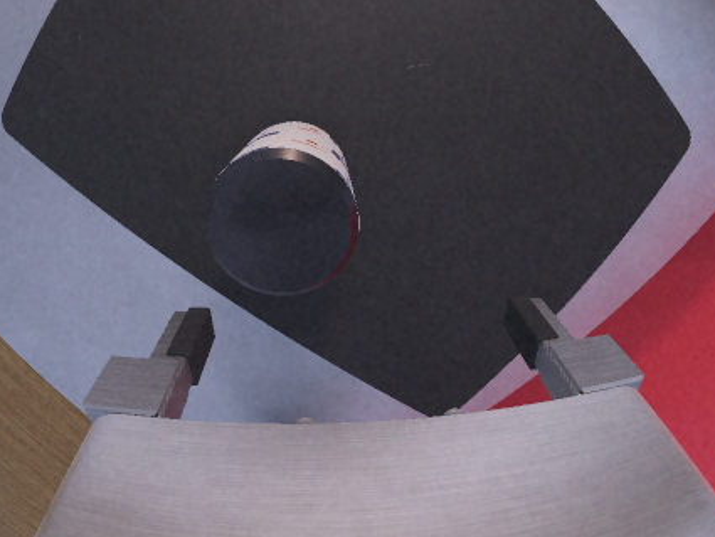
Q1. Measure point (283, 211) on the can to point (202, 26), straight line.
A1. About 15.9 cm

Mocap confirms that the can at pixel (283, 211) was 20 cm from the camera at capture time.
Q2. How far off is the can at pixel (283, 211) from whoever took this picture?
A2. 20 cm

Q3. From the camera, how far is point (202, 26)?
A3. About 25.4 cm

